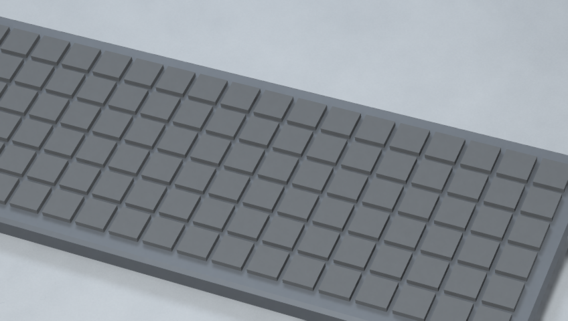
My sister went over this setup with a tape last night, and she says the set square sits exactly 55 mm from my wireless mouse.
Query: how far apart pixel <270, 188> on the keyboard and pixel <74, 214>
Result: 100 mm
